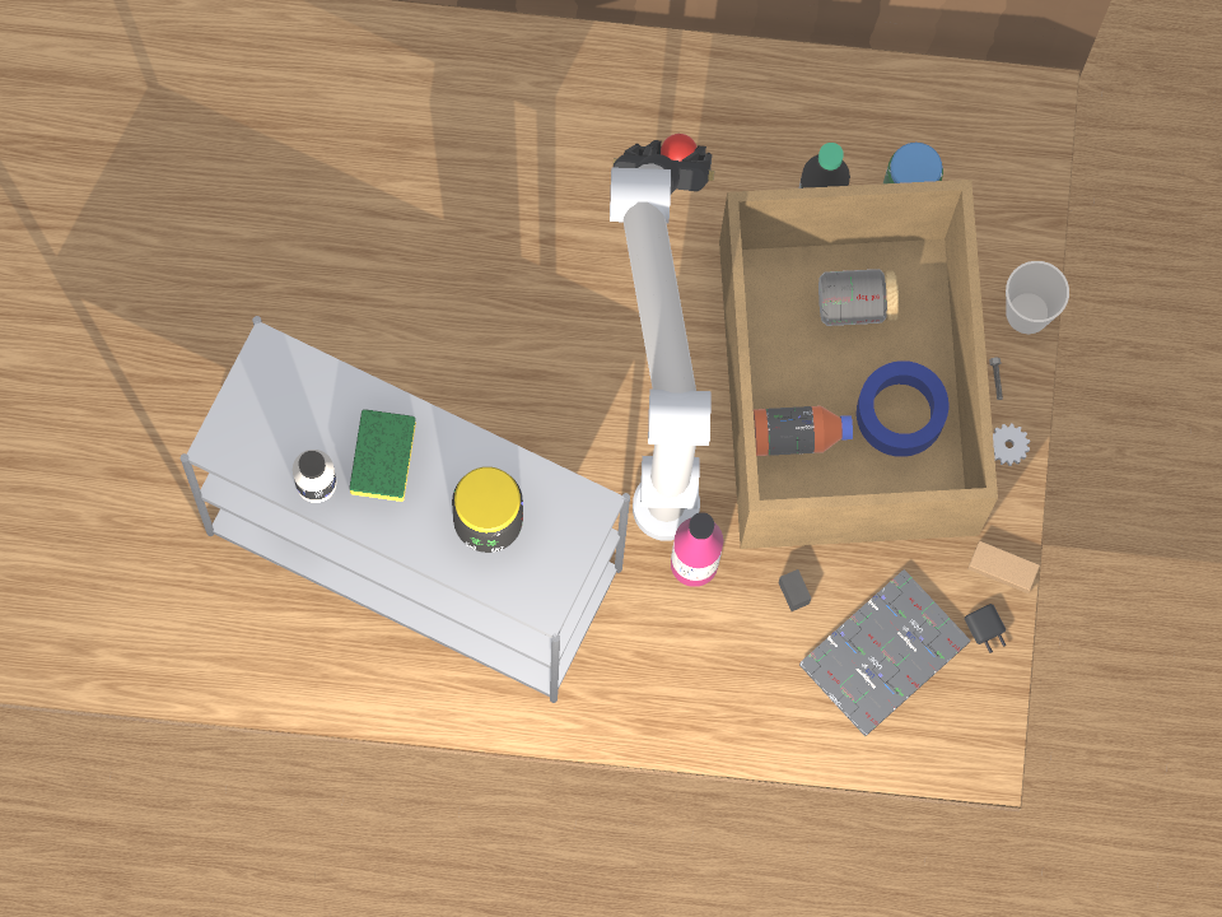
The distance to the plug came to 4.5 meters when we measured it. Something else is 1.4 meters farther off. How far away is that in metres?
5.9
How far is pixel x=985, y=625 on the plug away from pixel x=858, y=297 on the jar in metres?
0.38
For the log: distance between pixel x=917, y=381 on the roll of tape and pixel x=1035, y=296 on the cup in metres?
0.17
